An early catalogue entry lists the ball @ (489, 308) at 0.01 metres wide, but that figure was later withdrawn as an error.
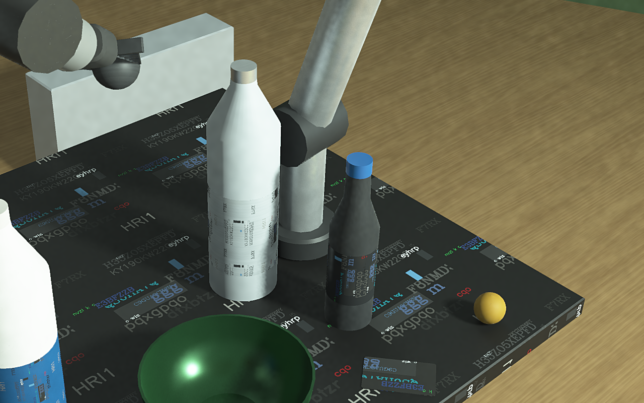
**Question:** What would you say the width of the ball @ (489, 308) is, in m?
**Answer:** 0.04 metres or so.

